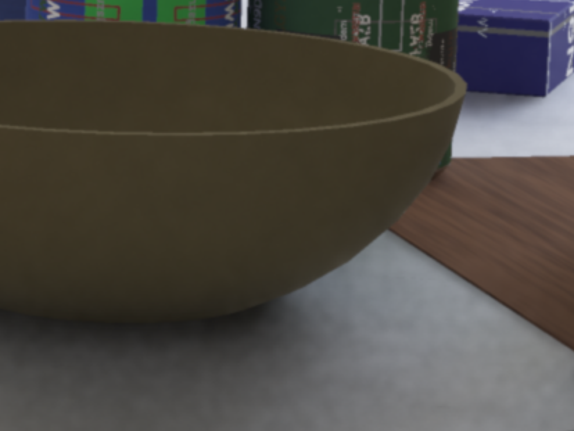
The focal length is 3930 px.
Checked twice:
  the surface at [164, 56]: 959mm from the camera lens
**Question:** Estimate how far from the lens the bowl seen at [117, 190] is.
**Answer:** 815mm.

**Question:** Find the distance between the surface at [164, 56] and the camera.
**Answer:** 959mm.

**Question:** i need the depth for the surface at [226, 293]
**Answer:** 849mm.

